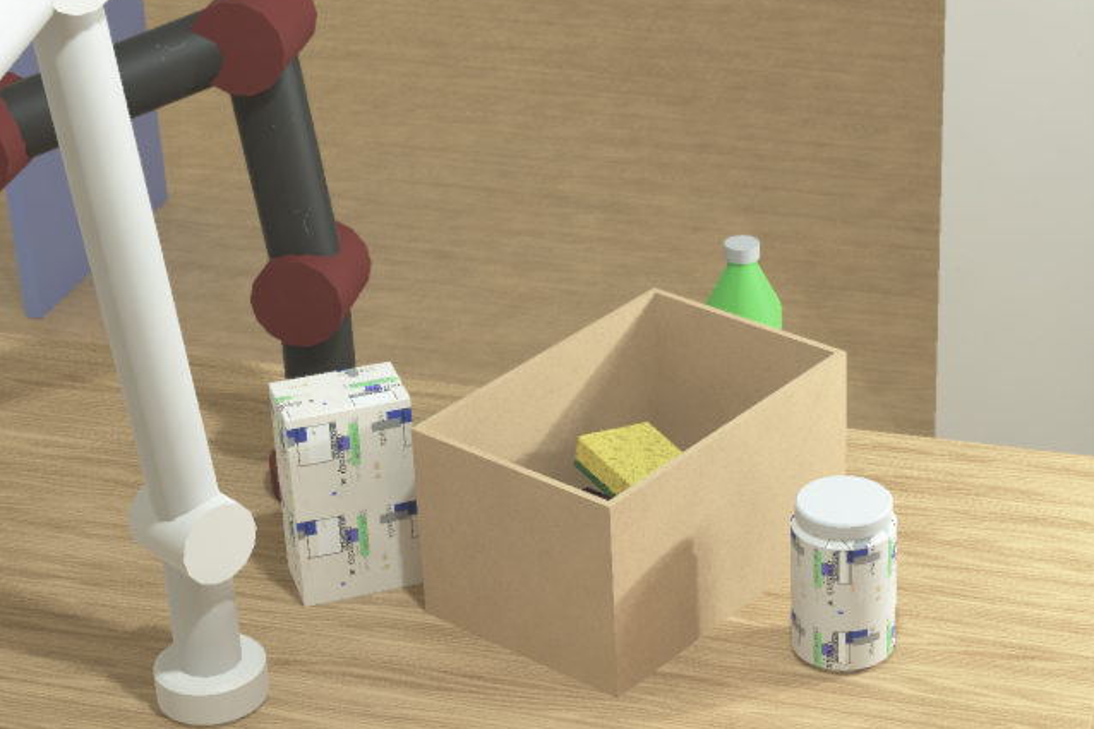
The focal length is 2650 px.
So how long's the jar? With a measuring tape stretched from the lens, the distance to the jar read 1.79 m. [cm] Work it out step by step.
Distance from the camera = 179.0 cm (from the question)
Edges: (843, 475), (843, 671)
Apparent size = 671 − 475 = 196 px
Actual size = distance from the camera × apparent size ÷ focal length = 179.0 × 196 ÷ 2650 = 13.2 cm
